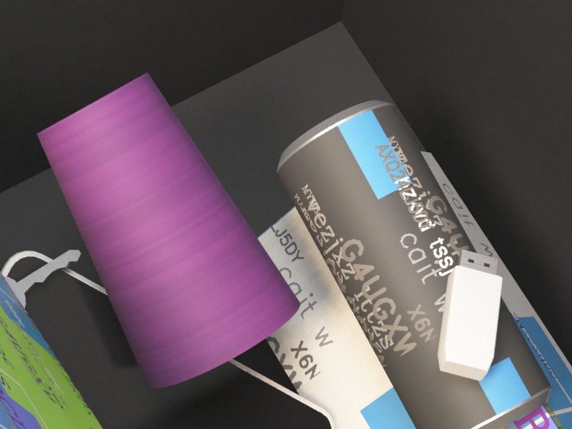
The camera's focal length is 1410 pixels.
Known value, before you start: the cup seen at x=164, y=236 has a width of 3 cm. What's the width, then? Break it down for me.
Physical size = 3.0 cm (as stated)
There's nothing to calculate: the width is 3.0 cm.
